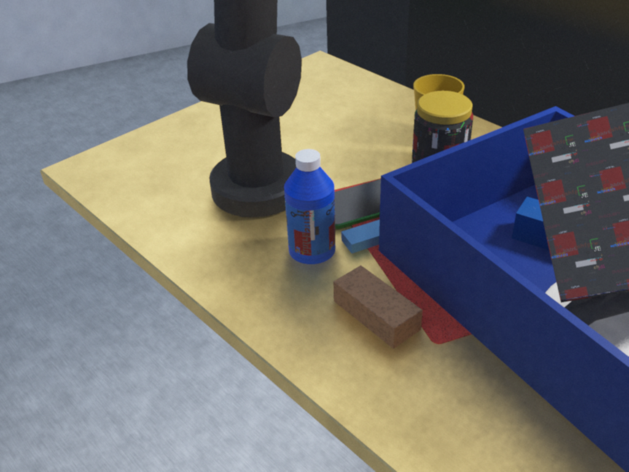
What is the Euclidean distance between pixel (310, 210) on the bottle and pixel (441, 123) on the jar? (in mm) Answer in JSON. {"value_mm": 254}
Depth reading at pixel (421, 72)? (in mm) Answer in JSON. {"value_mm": 1660}
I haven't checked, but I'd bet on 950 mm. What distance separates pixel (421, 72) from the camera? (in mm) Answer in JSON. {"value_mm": 1660}
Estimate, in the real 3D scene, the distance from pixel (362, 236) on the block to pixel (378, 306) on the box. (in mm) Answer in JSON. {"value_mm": 151}
